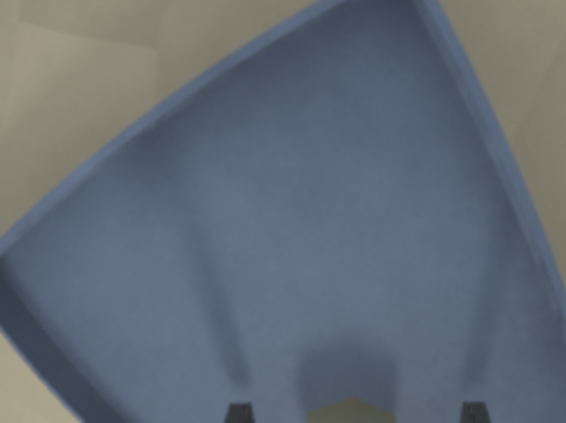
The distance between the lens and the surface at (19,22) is 0.12 m.
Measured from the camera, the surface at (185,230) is 0.14 m away.
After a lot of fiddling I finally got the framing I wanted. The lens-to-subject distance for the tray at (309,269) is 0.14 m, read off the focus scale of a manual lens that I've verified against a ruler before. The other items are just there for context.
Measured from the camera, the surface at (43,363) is 0.16 m away.
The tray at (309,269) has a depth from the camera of 0.14 m.
